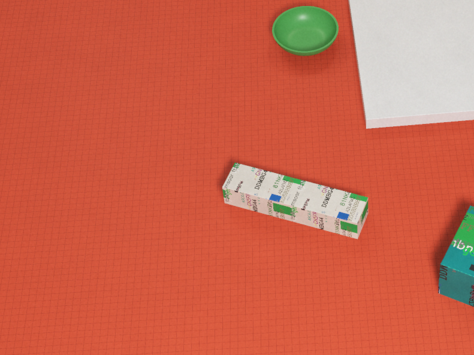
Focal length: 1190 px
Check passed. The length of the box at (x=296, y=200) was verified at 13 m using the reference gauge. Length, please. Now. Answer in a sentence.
It looks closer to 0.19 m, so I'd double-check that 13 m.
